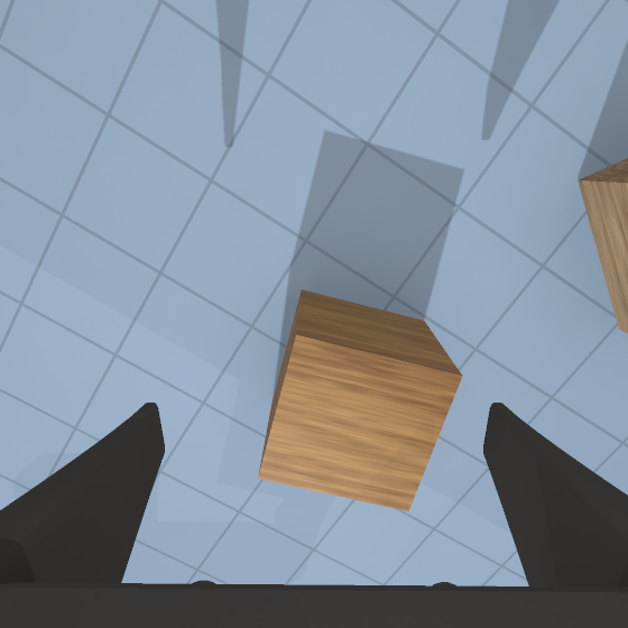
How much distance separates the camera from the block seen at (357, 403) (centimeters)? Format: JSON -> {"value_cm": 15}
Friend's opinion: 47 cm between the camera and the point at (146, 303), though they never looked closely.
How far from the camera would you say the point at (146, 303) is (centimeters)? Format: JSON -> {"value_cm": 19.7}
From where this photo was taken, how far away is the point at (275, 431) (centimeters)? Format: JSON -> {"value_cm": 15.3}
